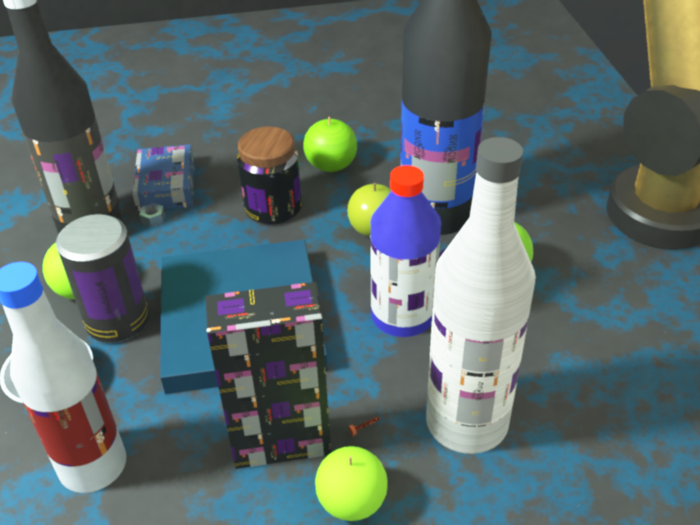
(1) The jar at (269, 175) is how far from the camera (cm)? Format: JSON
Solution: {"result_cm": 91.3}
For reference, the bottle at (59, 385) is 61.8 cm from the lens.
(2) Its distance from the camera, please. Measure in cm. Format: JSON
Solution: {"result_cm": 61.8}
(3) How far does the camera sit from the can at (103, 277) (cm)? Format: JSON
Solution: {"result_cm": 77.2}
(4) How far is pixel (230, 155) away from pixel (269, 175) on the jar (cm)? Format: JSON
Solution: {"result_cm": 18}
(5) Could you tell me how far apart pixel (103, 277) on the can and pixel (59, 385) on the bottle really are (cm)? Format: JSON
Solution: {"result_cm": 17.4}
